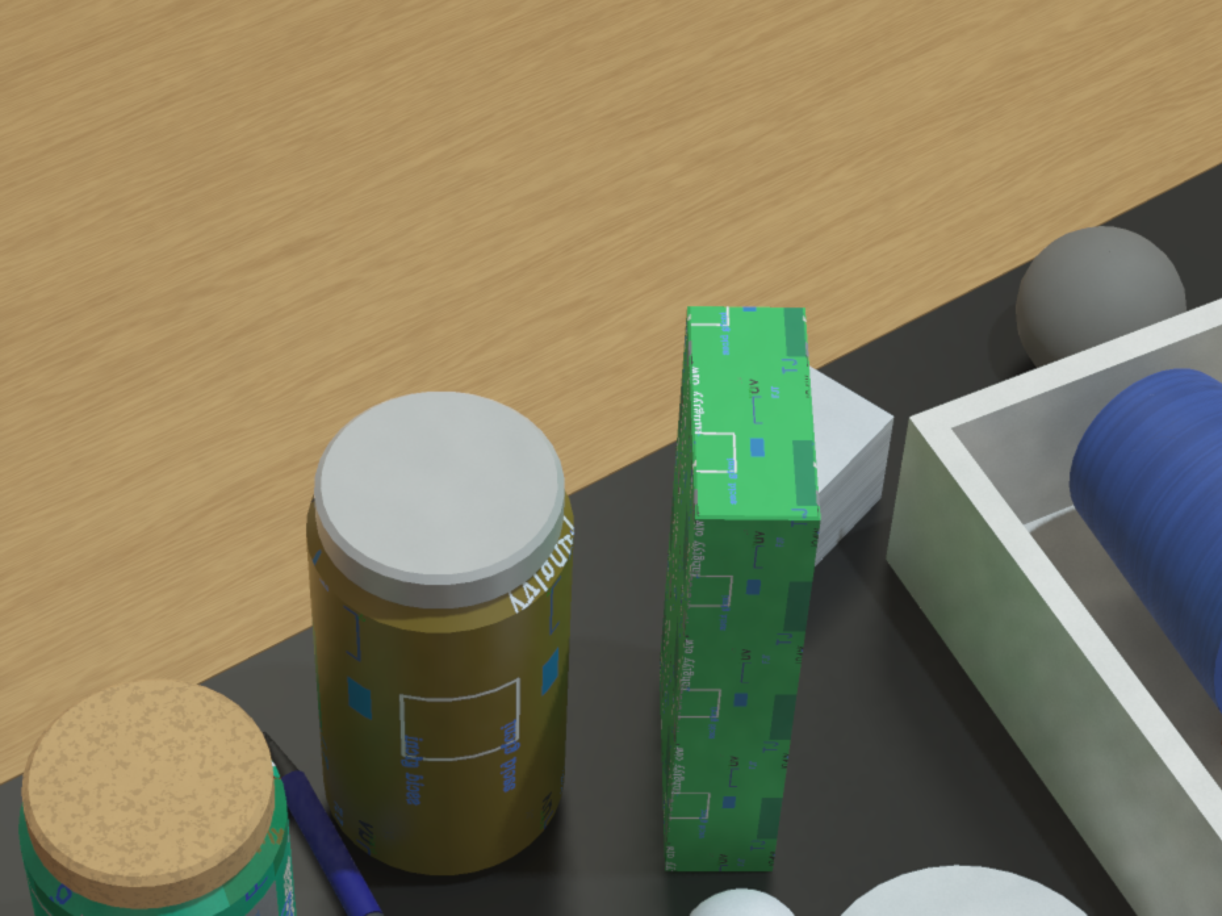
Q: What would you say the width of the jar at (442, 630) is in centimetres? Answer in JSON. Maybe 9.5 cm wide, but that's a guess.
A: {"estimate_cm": 7.5}
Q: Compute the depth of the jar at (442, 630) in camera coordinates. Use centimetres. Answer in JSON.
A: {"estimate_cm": 84.3}
